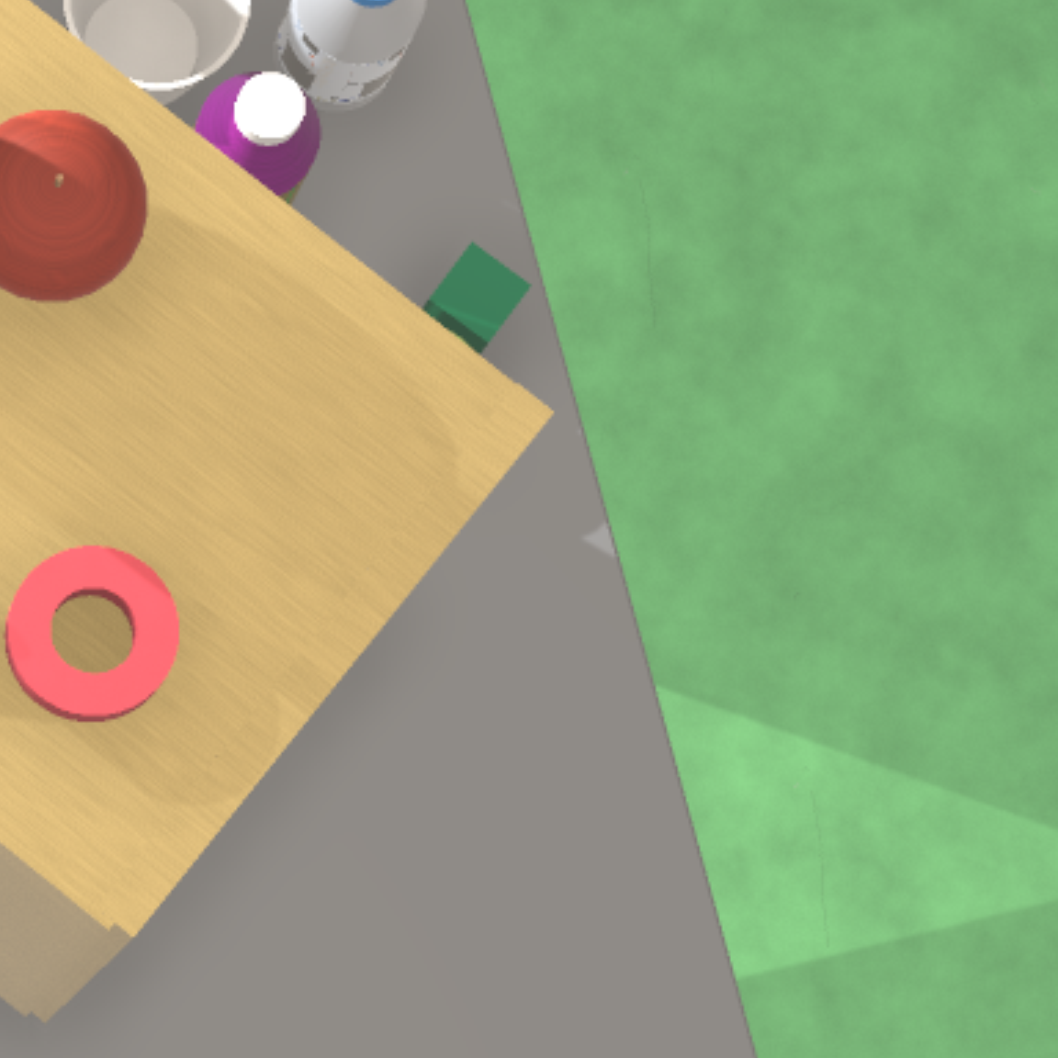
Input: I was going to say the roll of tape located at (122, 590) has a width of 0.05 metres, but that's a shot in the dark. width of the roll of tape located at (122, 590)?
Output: Probably around 0.06 metres.
